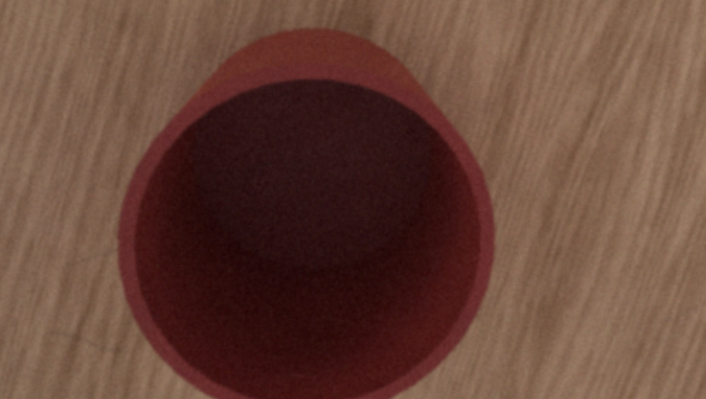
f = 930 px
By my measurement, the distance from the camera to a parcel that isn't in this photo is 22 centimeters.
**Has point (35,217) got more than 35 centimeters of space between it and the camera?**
No

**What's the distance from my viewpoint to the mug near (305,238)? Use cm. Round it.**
Approximately 28 centimeters

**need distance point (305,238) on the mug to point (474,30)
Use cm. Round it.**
Approximately 8 centimeters

